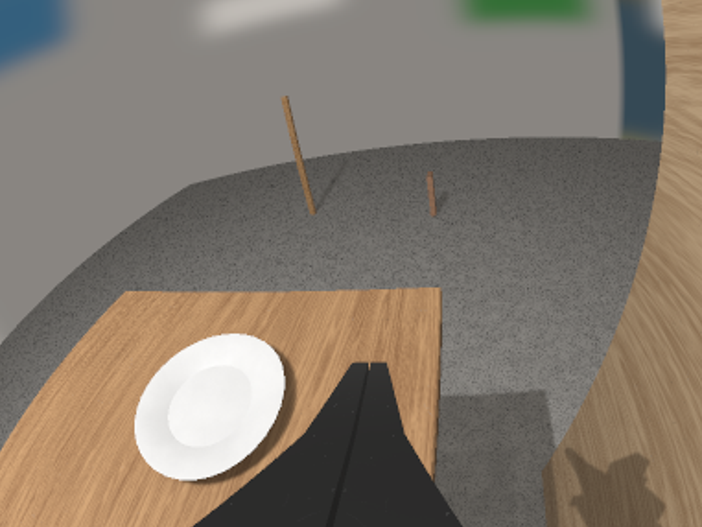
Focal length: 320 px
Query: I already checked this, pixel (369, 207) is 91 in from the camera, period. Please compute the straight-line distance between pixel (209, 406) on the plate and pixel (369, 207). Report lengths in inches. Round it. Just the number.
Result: 84
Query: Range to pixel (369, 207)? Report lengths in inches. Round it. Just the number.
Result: 91
